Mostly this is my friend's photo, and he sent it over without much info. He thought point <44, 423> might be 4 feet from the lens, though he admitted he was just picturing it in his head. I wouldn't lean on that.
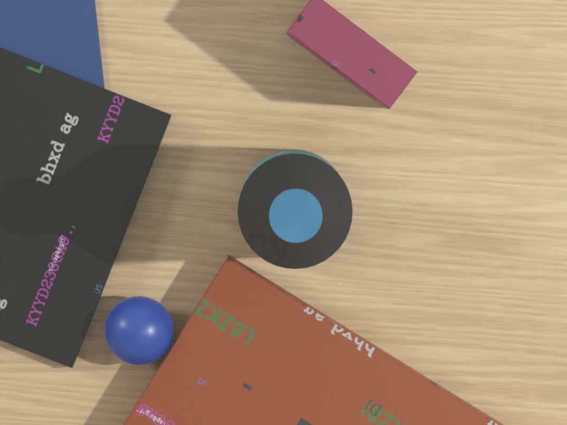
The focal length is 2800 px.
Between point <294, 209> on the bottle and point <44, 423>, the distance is 1 foot.
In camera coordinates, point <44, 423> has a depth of 6 feet.
